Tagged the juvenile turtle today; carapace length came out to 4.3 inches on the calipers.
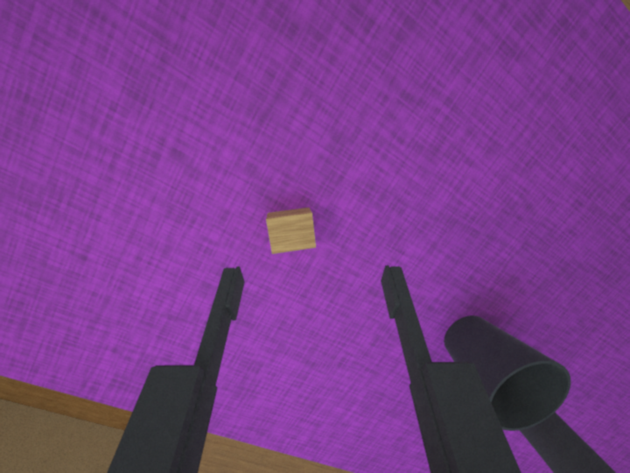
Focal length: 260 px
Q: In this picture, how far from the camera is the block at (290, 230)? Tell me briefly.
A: About 8.8 inches.
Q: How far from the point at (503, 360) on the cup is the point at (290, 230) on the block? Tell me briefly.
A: Roughly 9 inches in a straight line.
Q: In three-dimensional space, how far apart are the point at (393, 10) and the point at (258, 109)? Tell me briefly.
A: approx 5.3 inches
